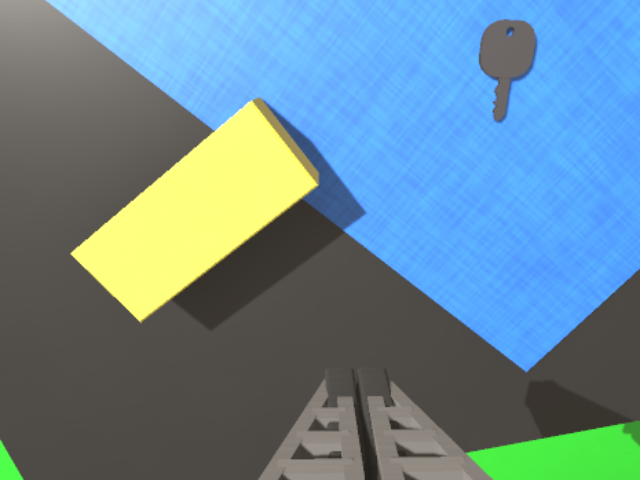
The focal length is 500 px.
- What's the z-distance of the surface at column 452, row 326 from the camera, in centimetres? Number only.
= 28.8
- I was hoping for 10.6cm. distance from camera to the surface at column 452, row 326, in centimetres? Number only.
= 28.8
